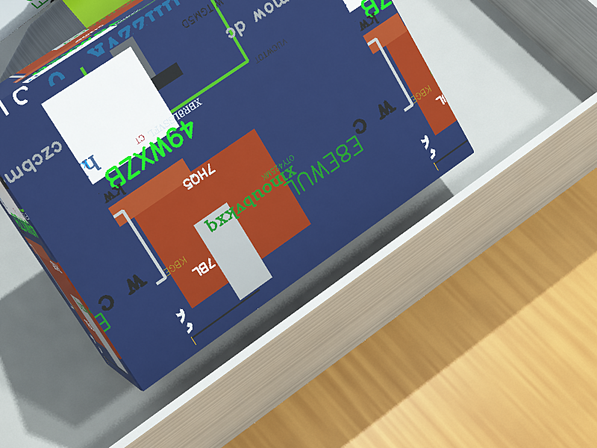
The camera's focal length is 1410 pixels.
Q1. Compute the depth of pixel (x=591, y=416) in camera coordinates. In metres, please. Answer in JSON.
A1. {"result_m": 0.716}

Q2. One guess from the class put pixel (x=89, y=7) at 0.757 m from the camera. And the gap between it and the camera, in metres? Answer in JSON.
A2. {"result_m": 0.768}

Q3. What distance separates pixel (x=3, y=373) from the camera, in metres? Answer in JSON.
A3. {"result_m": 0.747}

